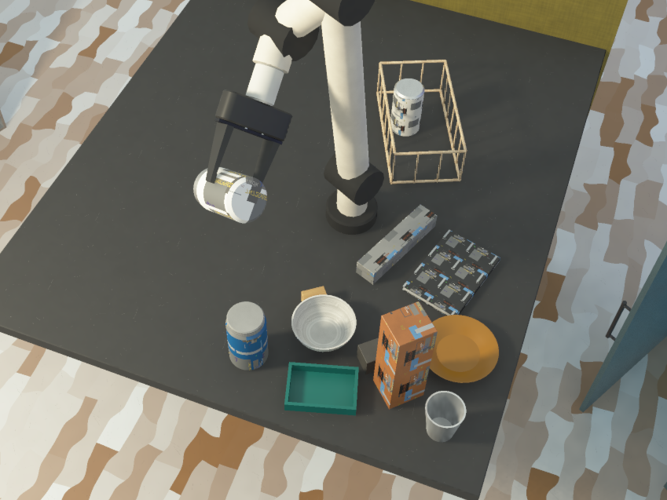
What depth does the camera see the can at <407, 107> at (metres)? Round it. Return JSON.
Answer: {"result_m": 2}
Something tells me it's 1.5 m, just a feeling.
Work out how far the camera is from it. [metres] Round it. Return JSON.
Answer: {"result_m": 2}
